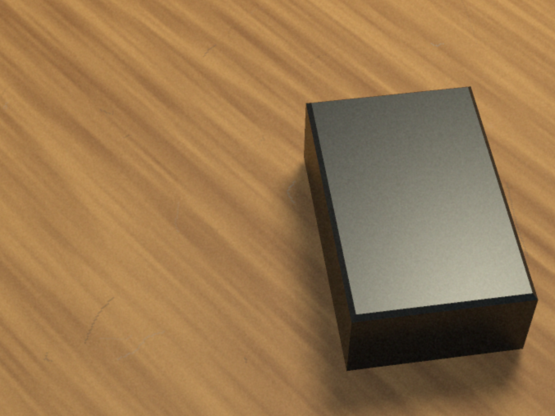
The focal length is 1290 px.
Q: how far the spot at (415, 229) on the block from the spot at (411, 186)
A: 1.1 cm
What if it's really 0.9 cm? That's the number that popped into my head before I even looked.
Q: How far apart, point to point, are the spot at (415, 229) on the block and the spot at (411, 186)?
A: 1.1 cm
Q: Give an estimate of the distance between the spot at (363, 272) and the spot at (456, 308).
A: 2 cm
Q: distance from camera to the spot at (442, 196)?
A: 27.6 cm
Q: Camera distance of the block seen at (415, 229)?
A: 27.1 cm
